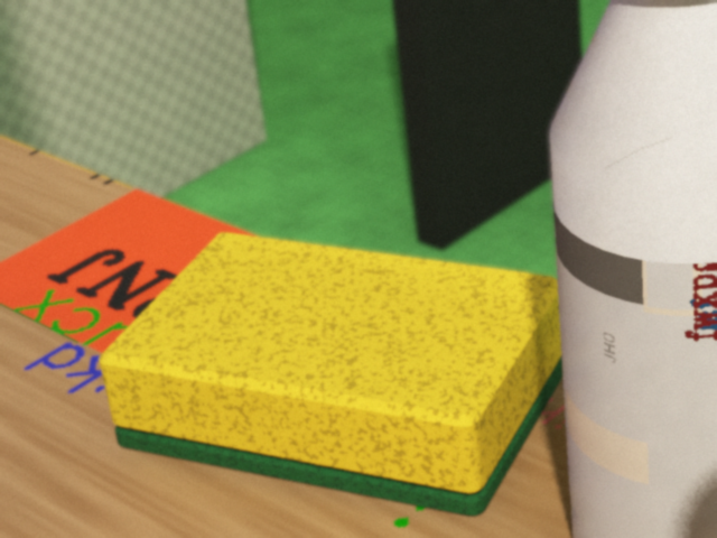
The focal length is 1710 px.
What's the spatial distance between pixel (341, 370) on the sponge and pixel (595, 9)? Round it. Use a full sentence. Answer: In the real scene, pixel (341, 370) on the sponge and pixel (595, 9) are separated by 188 cm, point to point.
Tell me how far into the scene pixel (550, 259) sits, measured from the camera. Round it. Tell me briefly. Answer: The z-distance from the camera to pixel (550, 259) is 171 cm.
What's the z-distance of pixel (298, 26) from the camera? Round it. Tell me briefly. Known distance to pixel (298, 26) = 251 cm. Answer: The distance between the lens and pixel (298, 26) is 251 cm.
